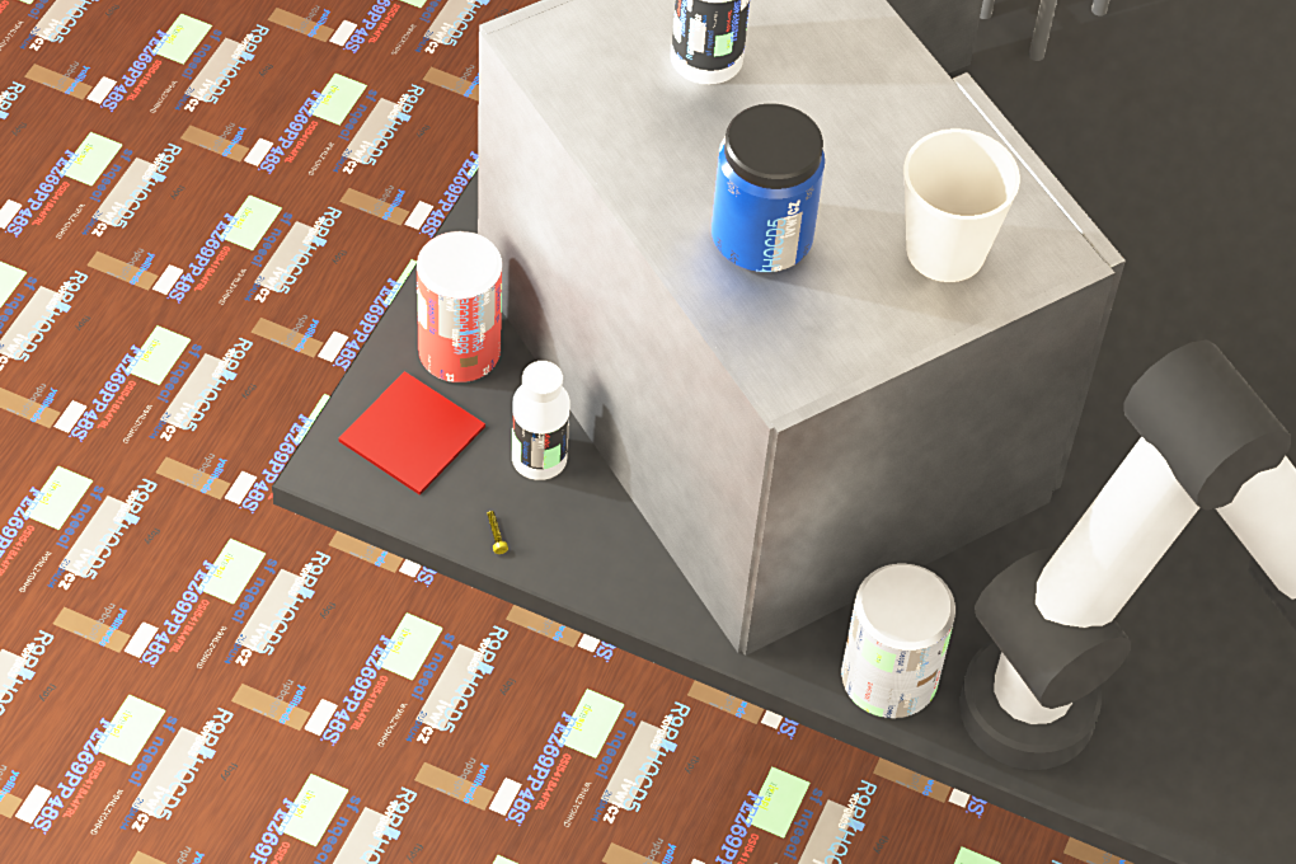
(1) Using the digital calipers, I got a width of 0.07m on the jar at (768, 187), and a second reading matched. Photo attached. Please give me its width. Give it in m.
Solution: 0.07m
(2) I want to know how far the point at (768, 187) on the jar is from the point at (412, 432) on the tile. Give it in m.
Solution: 0.46m
